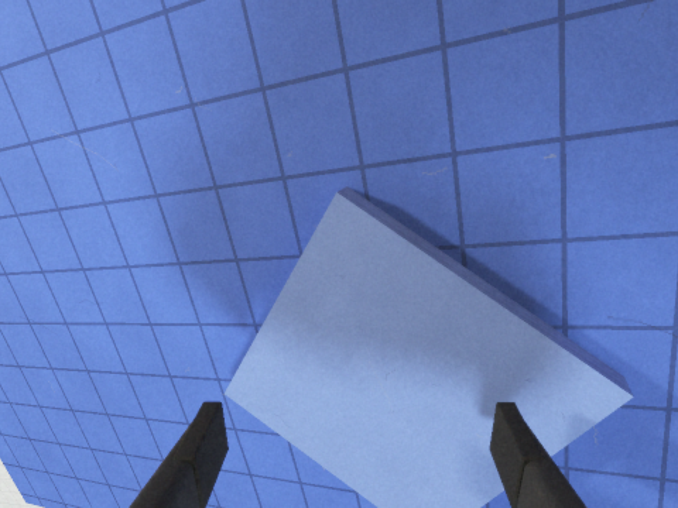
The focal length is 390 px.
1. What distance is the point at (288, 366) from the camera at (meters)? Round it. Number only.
0.15
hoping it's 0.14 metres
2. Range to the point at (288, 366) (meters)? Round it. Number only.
0.15
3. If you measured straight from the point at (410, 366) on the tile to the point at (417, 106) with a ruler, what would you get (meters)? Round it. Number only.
0.08
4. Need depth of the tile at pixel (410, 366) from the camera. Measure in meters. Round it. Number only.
0.13
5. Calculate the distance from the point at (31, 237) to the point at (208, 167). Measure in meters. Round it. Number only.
0.11
